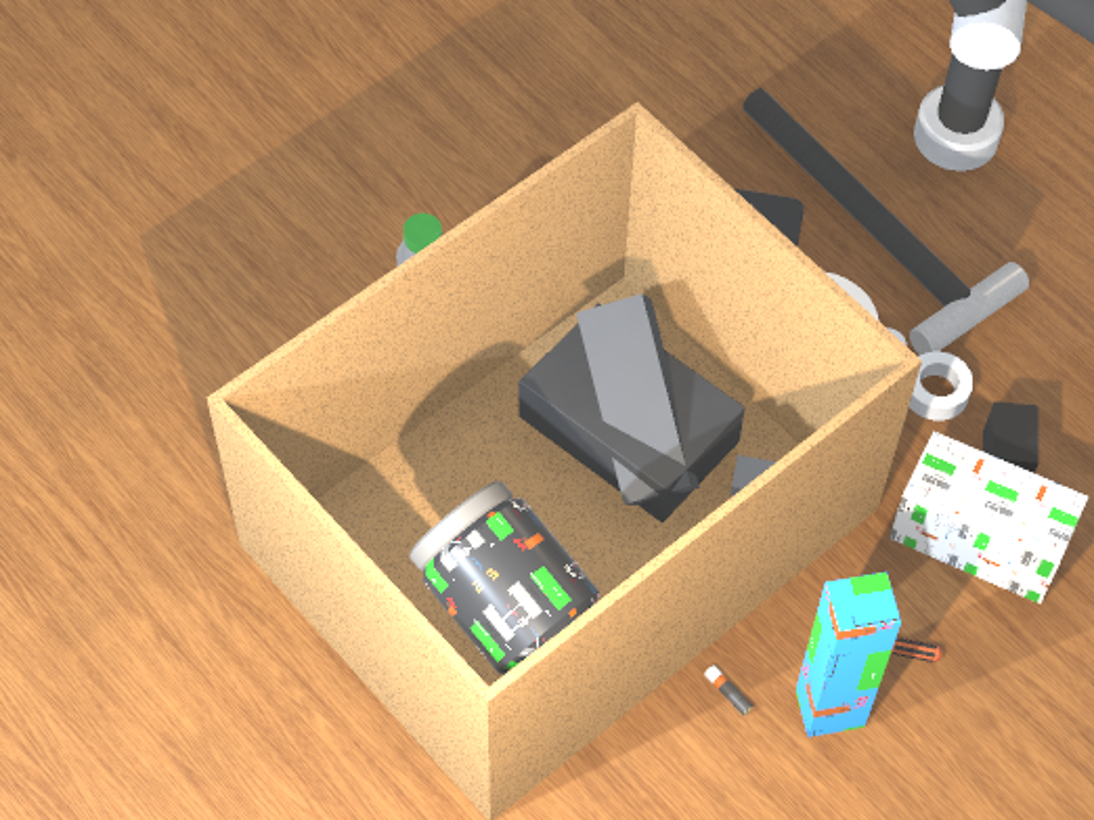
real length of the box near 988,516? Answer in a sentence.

It comes to about 0.13 m.

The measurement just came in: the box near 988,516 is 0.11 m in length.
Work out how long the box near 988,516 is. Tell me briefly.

0.11 m end to end.

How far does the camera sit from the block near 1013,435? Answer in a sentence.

That's 1.54 m.

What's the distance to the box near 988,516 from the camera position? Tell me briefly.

1.48 m.

